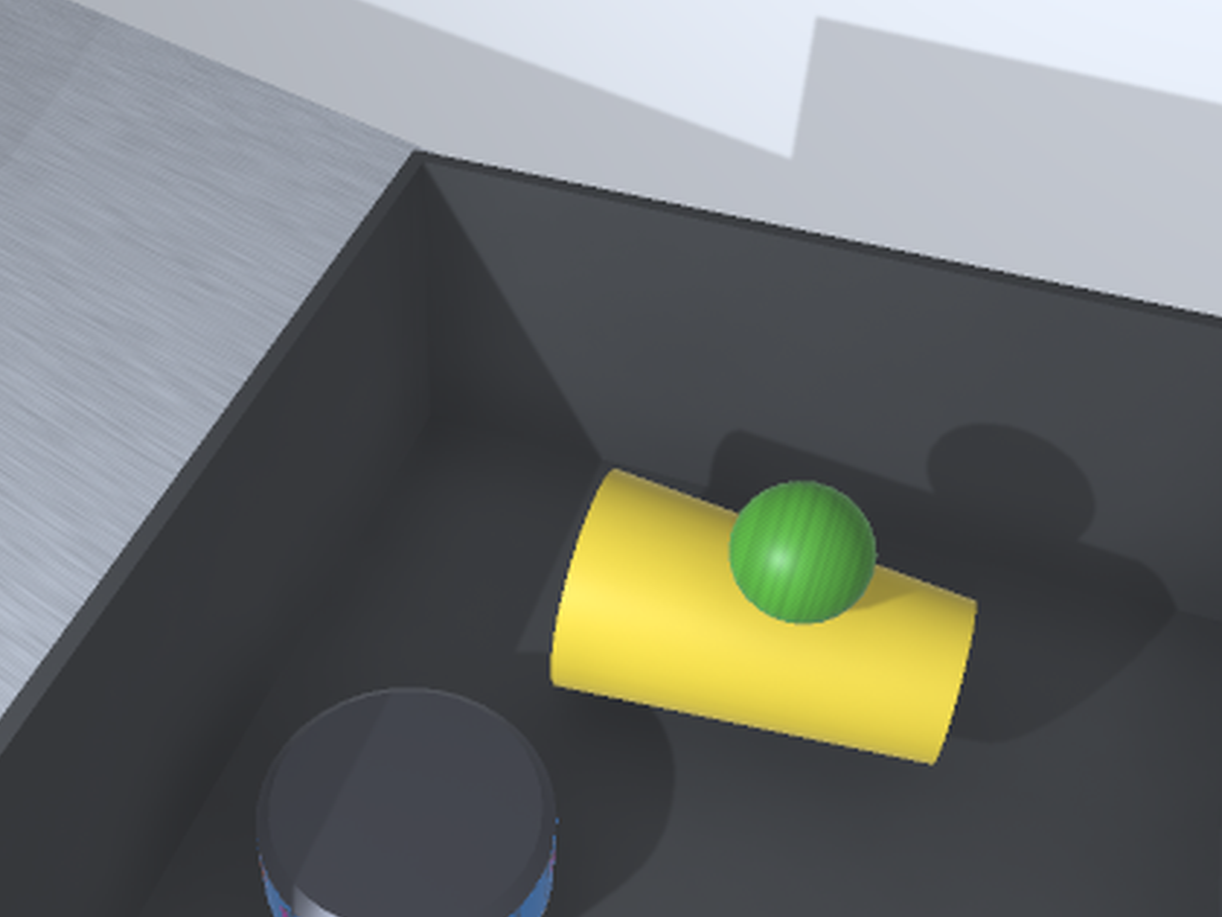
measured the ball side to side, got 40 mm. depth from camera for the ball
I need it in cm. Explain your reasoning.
True span = 4.0 cm (your figure)
Endpoints: (751, 502), (852, 603)
Span in pixels = sqrt((852 - 751)^2 + (603 - 502)^2) = 143 px
Focal length: about 1470 px
Distance = focal length * true span / span in pixels = 1470 * 4.0 / 143 = 41.1 cm
